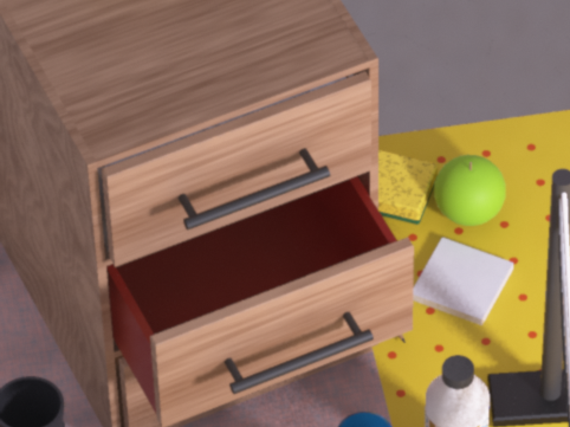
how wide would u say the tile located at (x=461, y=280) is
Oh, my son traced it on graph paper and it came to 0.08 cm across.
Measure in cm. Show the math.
0.08 cm can't be right, so I'll go by the picture.
Distance ≈ 384.0 cm
Edge pixels: (424, 267), (498, 294)
Span in the image = sqrt((498 - 424)^2 + (294 - 267)^2) = 79 px
Focal length ≈ 3930 px
True span = distance * span in the image / focal length = 384.0 * 79 / 3930 = 7.7 cm
